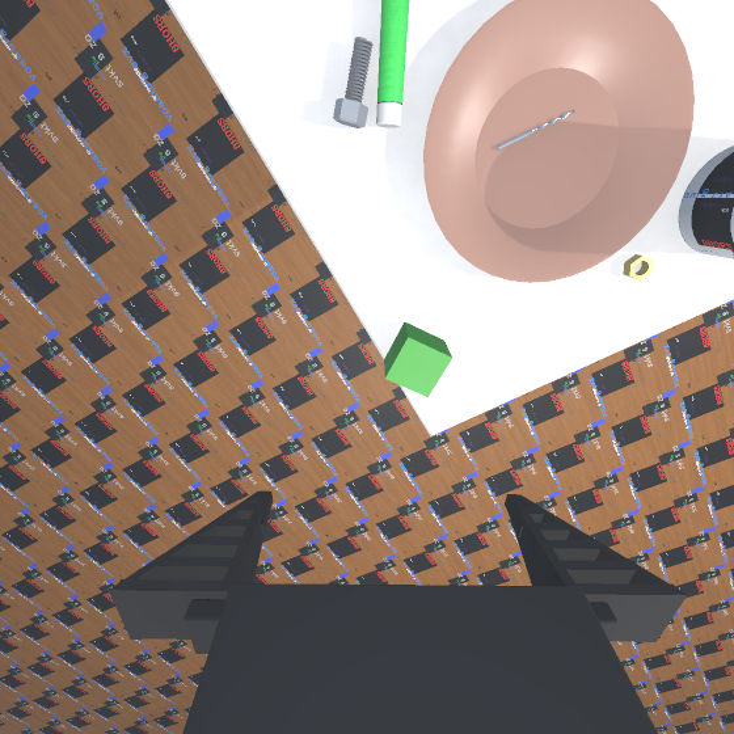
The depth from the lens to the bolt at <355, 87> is 24 centimetres.
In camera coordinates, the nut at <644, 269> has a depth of 29 centimetres.
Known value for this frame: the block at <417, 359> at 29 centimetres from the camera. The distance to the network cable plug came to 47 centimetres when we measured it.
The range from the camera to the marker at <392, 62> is 23 centimetres.
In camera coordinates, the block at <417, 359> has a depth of 29 centimetres.
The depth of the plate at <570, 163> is 26 centimetres.
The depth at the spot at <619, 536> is 125 centimetres.
